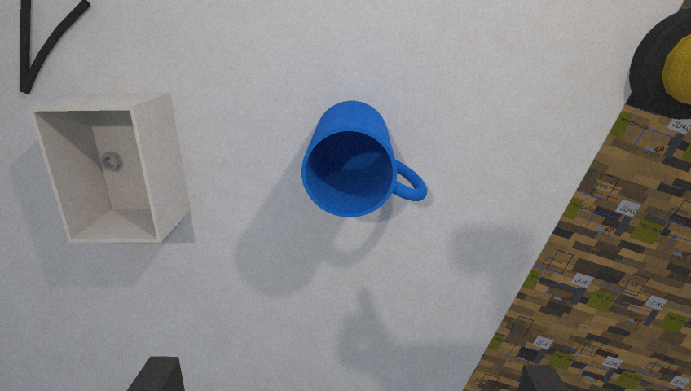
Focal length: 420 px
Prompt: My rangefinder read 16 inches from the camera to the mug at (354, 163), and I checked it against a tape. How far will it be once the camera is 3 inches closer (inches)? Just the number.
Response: 13

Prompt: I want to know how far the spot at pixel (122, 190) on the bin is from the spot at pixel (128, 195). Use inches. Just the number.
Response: 0.3

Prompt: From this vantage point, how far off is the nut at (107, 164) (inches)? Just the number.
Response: 16.2

